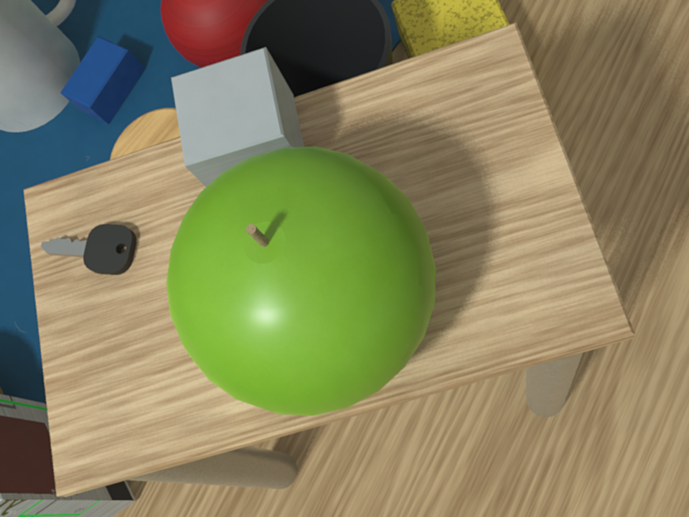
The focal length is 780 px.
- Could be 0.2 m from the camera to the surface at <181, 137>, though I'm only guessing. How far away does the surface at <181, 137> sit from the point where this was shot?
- roughly 0.254 m
